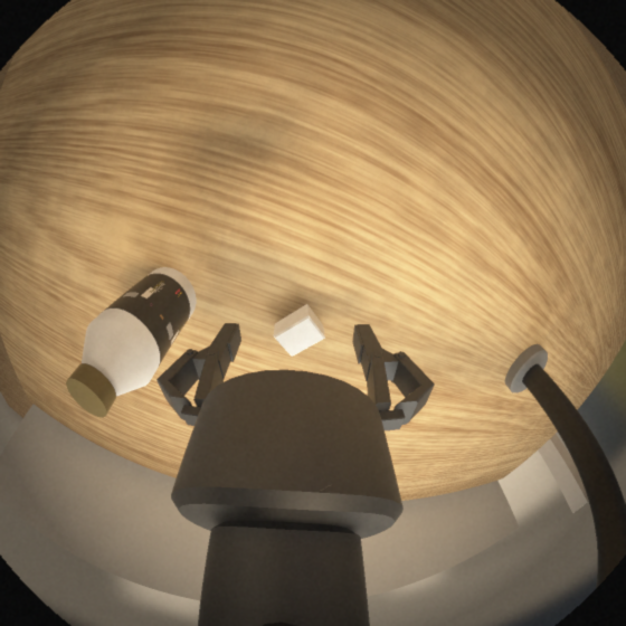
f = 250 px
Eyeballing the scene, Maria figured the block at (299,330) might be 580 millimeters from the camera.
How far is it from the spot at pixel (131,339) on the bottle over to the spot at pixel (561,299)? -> 499 millimeters or so.
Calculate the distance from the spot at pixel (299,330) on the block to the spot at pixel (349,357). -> It's about 74 millimeters.
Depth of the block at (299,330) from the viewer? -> It's about 199 millimeters away.
